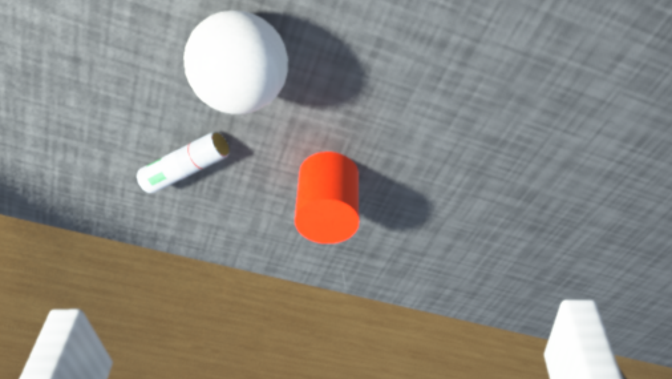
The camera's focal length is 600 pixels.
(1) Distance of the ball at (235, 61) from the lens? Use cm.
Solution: 23.5 cm
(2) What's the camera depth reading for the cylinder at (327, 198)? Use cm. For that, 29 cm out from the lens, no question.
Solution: 29 cm
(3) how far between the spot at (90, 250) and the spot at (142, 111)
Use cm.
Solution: 151.9 cm
